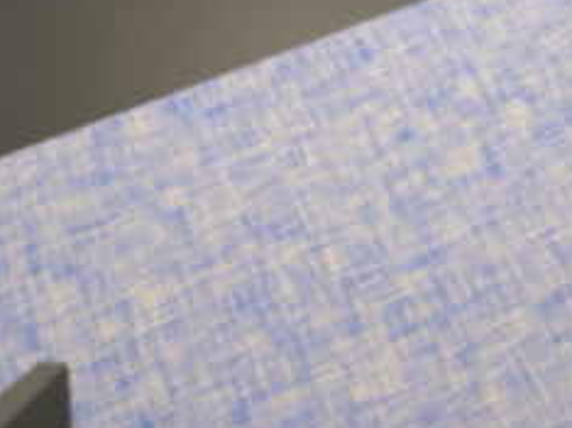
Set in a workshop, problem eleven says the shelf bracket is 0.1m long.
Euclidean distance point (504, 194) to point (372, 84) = 0.09m
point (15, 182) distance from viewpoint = 0.358m
